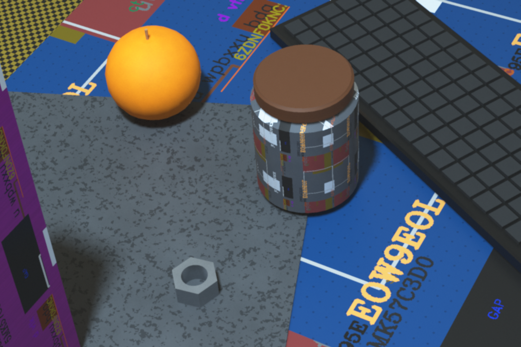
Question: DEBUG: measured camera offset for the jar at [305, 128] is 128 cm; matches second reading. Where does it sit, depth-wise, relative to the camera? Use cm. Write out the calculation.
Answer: Depth = 128.0 cm (from the question)
So the depth is 128.0 cm.
